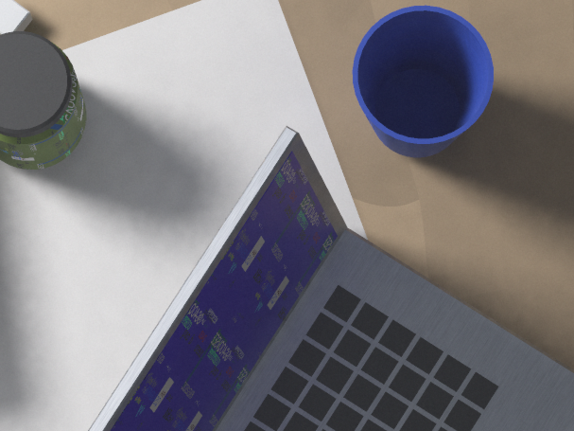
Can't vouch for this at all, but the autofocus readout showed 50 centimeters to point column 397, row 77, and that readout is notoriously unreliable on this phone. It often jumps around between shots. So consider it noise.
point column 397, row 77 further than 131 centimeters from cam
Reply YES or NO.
YES
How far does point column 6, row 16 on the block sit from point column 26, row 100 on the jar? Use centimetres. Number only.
11
